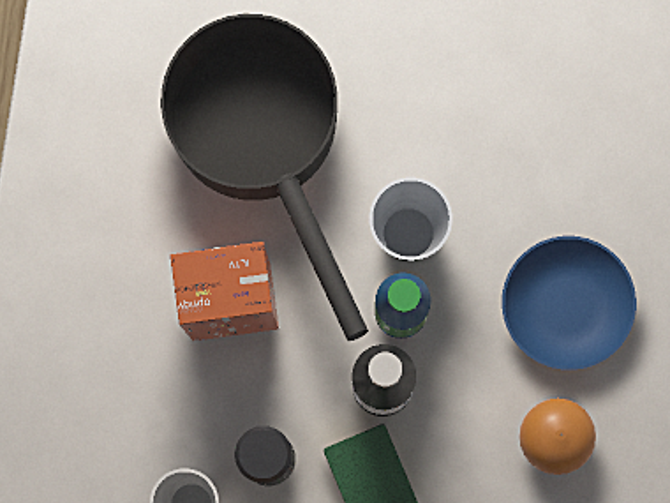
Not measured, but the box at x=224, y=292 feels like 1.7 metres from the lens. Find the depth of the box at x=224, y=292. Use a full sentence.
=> The distance from the camera to the box at x=224, y=292 is 2.06 metres.
